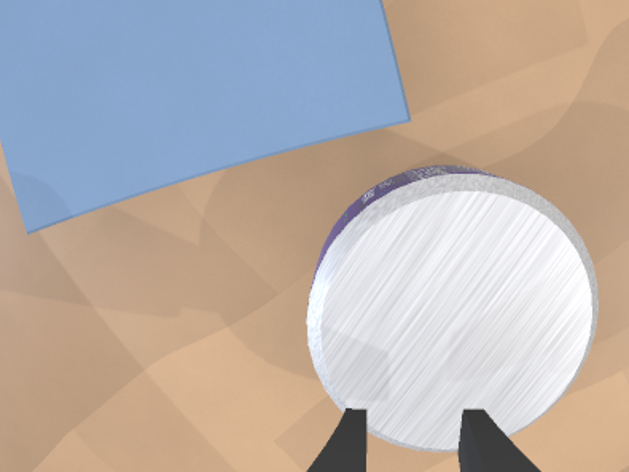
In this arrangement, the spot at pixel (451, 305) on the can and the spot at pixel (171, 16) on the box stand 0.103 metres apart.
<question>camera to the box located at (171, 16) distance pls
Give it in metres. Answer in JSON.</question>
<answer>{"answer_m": 0.118}</answer>
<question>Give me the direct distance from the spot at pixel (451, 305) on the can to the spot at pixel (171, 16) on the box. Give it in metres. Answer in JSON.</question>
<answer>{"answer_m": 0.103}</answer>
